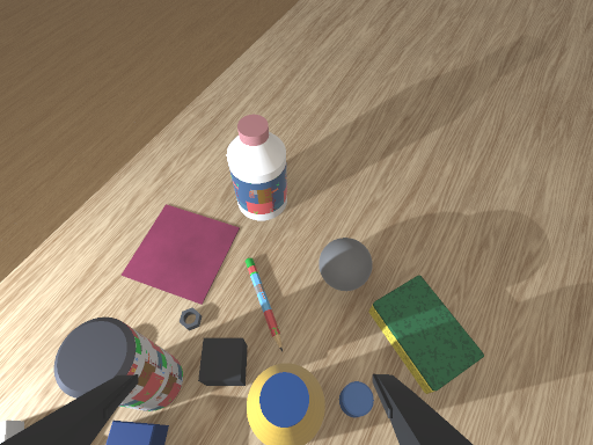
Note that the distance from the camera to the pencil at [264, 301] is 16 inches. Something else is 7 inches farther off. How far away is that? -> 23 inches
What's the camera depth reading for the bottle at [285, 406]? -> 8.9 inches
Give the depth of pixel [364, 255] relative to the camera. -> 15.2 inches
